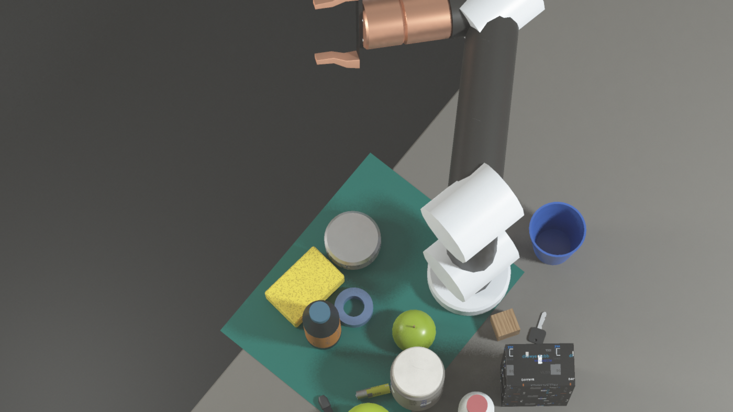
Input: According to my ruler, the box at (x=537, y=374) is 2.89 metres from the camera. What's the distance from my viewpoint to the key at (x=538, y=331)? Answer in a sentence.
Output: The camera is 3.07 metres from the key at (x=538, y=331).
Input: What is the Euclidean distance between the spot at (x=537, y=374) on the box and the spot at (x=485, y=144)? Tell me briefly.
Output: Straight line: 0.34 metres.
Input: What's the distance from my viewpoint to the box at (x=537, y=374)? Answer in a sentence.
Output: You said it's 2.89 metres.
